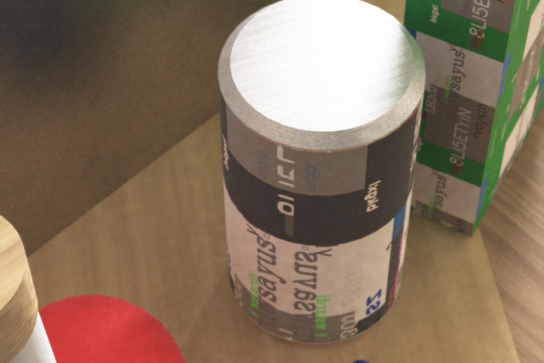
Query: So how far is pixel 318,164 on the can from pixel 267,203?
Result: 0.03 meters
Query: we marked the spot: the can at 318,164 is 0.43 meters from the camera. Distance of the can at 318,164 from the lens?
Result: 0.43 meters
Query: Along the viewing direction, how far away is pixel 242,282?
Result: 0.51 meters
